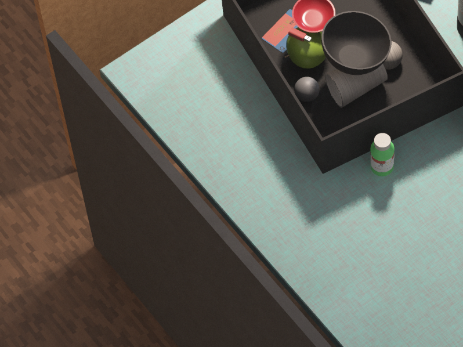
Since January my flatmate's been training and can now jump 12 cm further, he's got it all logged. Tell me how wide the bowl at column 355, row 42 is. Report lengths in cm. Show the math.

Depth: about 409.1 cm
Opposite edges: (331, 17), (379, 66)
Size in the image = sqrt((379 - 331)^2 + (66 - 17)^2) = 69 px
Focal length: about 2210 px
Actual size = depth * size in the image / focal length = 409.1 * 69 / 2210 = 12.8 cm
